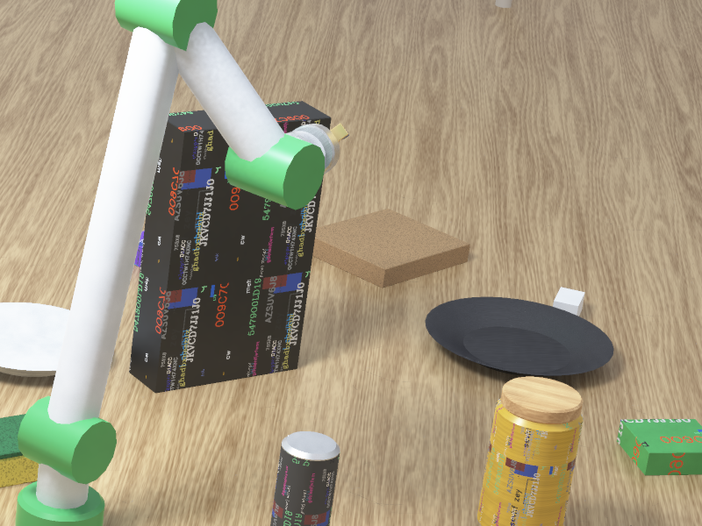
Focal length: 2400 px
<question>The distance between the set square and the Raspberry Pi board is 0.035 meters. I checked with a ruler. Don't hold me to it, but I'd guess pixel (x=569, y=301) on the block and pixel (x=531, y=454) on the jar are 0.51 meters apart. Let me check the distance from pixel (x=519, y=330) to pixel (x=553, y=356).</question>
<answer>0.07 meters</answer>
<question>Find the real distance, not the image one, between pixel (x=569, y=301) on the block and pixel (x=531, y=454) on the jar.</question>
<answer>0.61 meters</answer>
